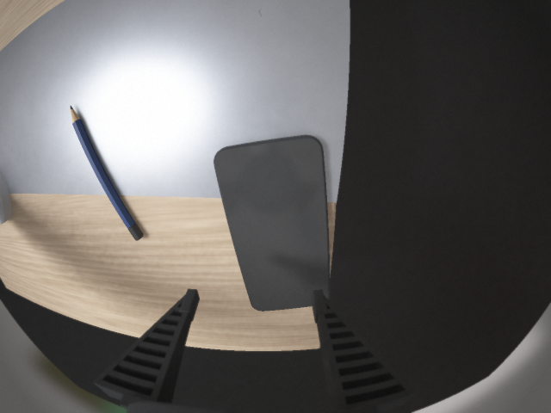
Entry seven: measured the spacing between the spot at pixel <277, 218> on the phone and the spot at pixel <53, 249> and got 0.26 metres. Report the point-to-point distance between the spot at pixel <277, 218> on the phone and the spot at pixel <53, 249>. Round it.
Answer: As the crow flies, the spot at pixel <277, 218> on the phone to the spot at pixel <53, 249> is 0.26 metres.
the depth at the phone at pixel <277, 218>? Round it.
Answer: The phone at pixel <277, 218> is at a depth of 0.15 metres.
